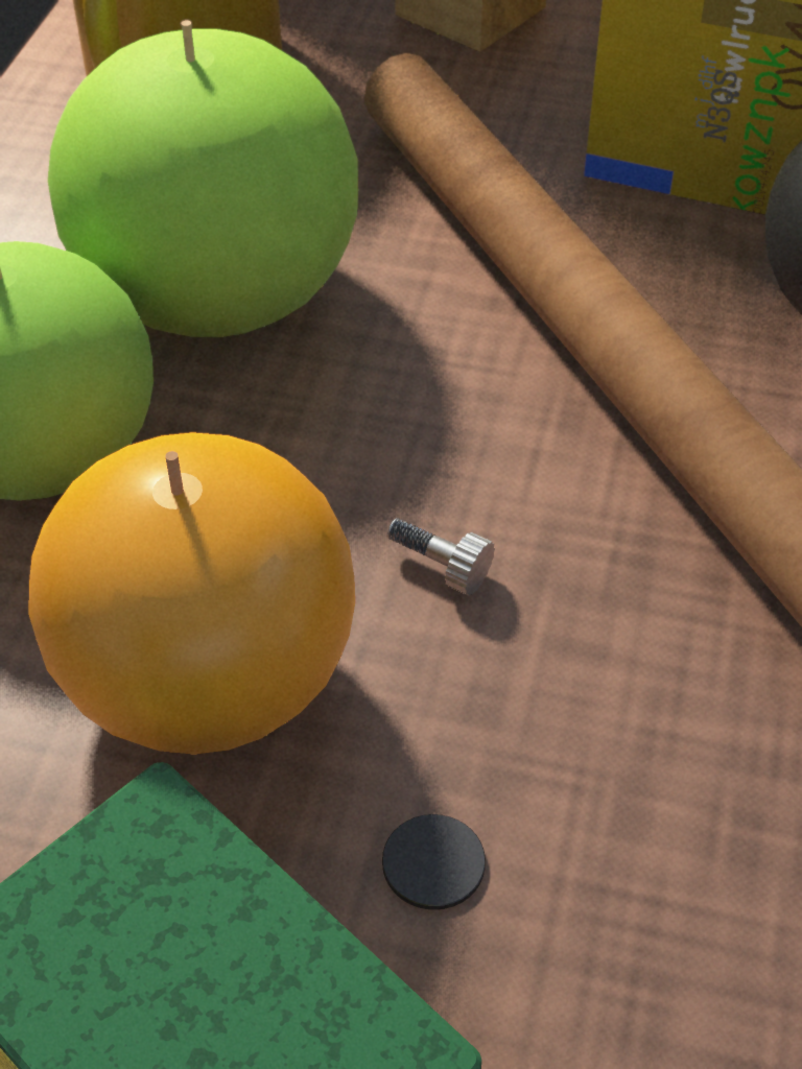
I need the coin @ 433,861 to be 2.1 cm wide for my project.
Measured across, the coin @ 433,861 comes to 2.2 cm.
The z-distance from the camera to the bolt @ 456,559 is 36.6 cm.
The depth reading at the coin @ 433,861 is 32.4 cm.
